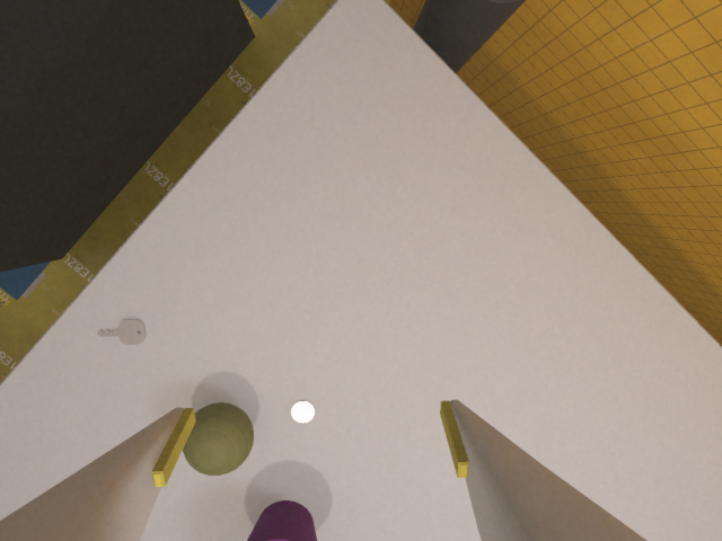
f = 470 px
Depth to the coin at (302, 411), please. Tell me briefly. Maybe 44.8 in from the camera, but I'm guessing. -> 19.4 in from the camera.
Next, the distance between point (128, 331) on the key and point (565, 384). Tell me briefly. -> It's about 17.9 in.
